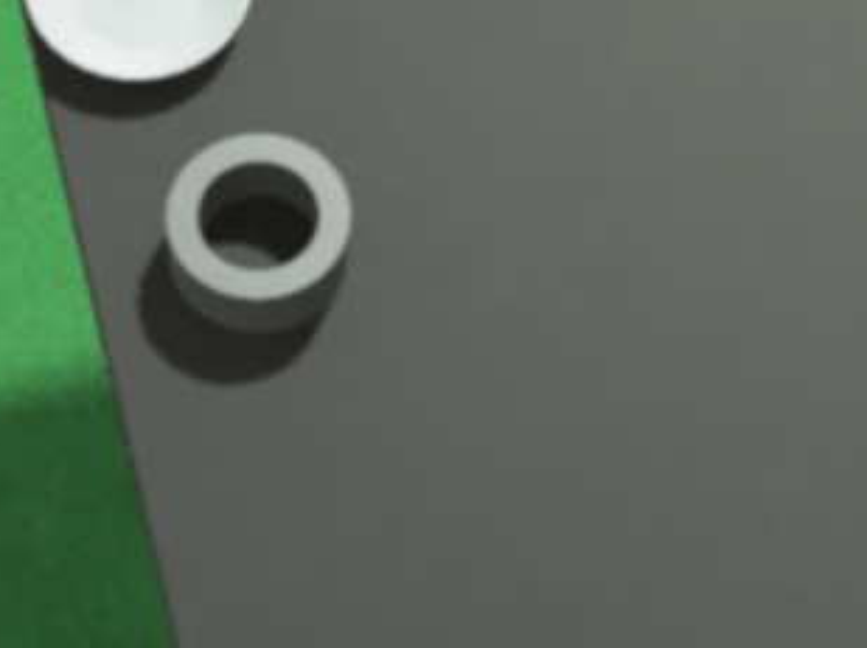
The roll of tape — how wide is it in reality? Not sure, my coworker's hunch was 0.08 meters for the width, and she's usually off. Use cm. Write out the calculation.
Distance from the camera ≈ 334.7 cm
Opposite edges: (169, 234), (349, 234)
Apparent size = 349 − 169 = 180 px
Focal length ≈ 5450 px
Actual size = distance from the camera × apparent size / focal length = 334.7 × 180 / 5450 = 11.1 cm
